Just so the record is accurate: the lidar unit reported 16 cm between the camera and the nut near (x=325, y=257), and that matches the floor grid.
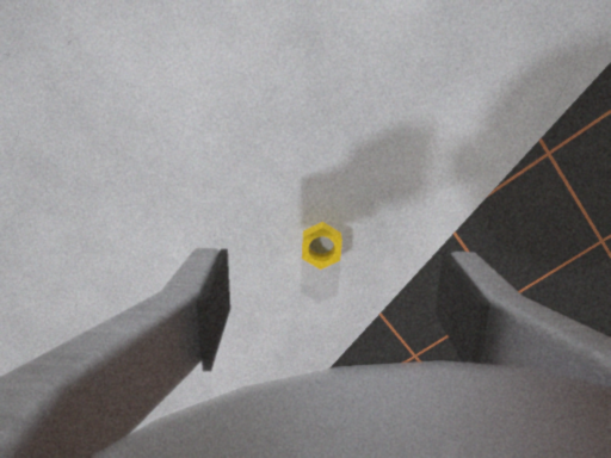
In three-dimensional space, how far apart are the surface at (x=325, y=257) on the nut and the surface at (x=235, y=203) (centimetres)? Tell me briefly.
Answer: It comes to 3.8 cm.
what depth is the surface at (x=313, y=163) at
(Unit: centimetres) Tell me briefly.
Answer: It's 15.3 cm away.
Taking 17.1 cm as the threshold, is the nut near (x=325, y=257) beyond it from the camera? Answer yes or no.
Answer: No.
